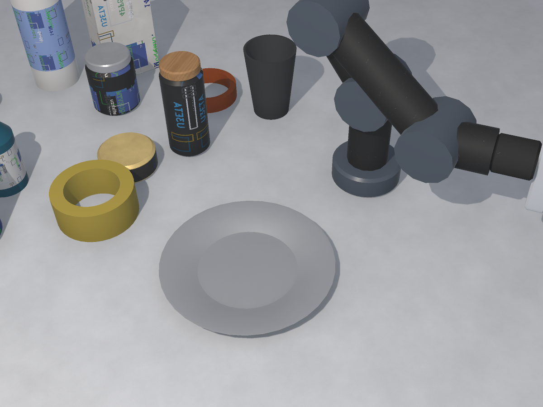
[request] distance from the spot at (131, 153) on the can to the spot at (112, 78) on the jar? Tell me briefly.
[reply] About 14.5 cm apart.
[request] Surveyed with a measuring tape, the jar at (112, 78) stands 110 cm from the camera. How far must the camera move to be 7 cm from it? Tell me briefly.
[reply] Going by the figure you gave, it's 103 cm.
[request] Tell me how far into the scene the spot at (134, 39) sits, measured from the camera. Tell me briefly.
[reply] Depth: 119.4 cm.
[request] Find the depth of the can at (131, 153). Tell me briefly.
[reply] That's 103.1 cm.
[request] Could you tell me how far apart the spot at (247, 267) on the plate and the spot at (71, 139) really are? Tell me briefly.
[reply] It comes to 39.6 cm.
